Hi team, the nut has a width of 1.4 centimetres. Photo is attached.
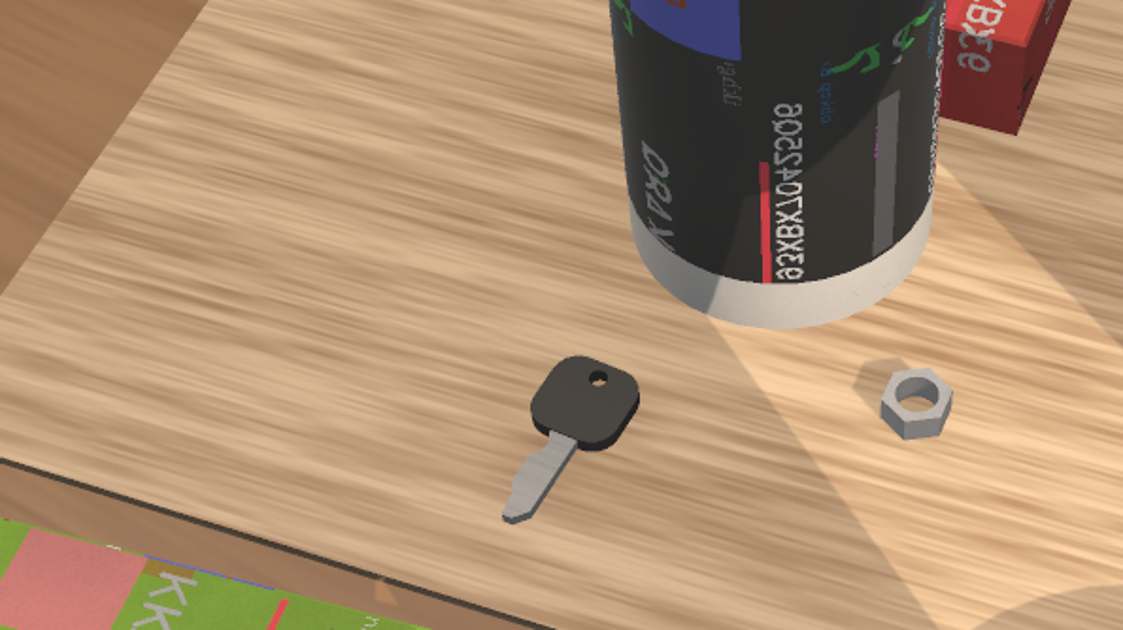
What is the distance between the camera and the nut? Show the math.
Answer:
Physical size = 1.4 cm (given)
Opposite edges: (885, 390), (947, 417)
Size in the image = sqrt((947 - 885)**2 + (417 - 390)**2) = 68 px
Focal length ~ 2290 px
Depth = focal length * physical size / size in the image = 2290 * 1.4 / 68 = 47.1 cm
